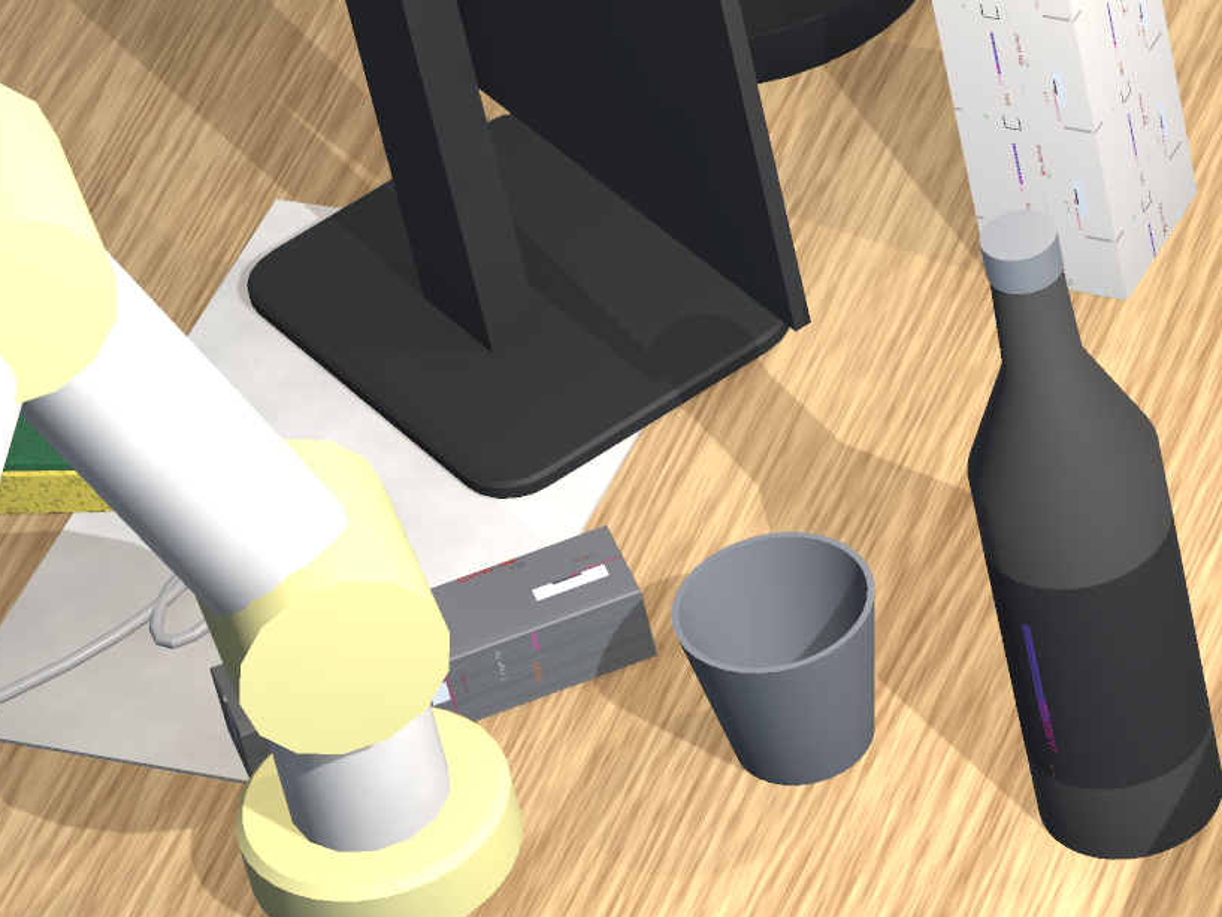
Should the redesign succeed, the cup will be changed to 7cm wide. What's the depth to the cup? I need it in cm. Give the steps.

True span ≈ 7.7 cm
Endpoints: (687, 658), (874, 658)
Span in the image = 874 - 687 = 187 px
Focal length ≈ 8310 px
Distance = focal length × true span / span in the image = 8310 × 7.7 / 187 = 342.2 cm
